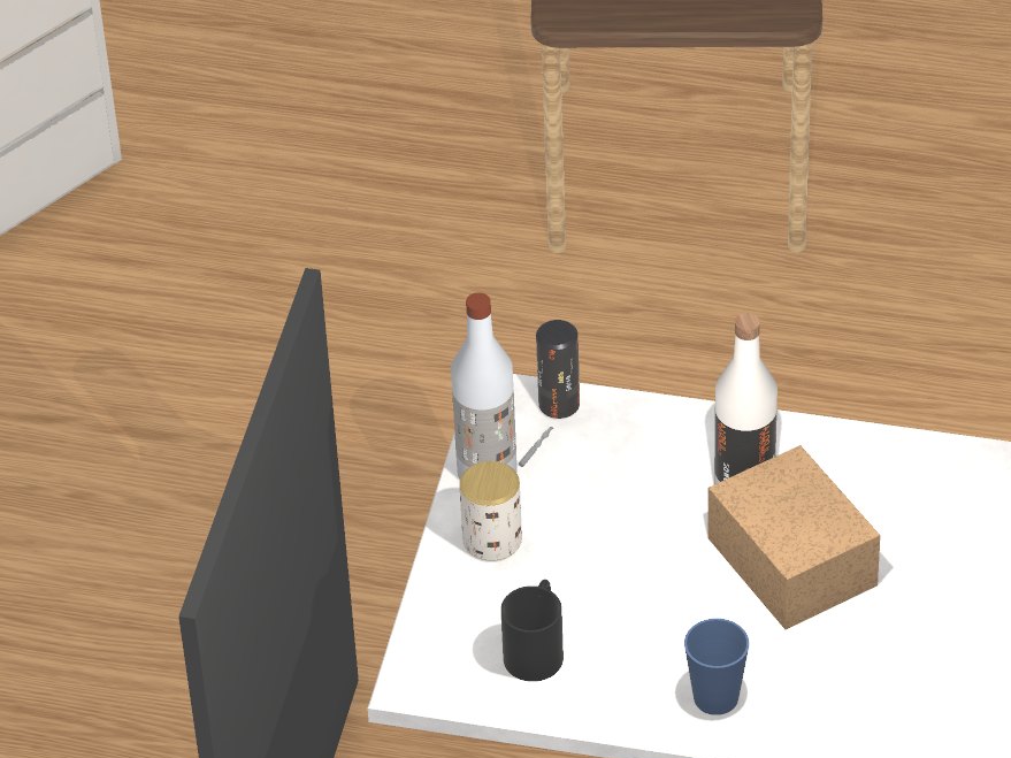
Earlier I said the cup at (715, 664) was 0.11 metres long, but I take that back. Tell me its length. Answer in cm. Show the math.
Depth ≈ 468.7 cm
Endpoints: (716, 618), (716, 714)
Size in the image = 714 - 618 = 96 px
Focal length ≈ 3940 px
Real size = depth * size in the image / focal length = 468.7 * 96 / 3940 = 11.4 cm
